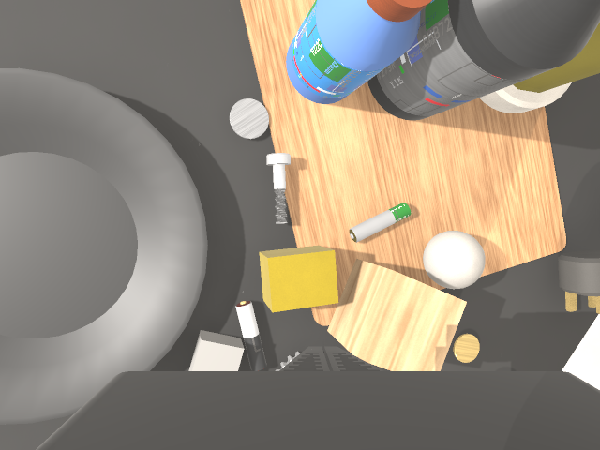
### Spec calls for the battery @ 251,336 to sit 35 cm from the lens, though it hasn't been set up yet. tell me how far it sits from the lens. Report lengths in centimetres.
25.8

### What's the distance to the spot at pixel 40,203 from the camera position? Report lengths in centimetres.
23.2

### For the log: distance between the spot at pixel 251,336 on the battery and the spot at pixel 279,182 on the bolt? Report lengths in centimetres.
9.9

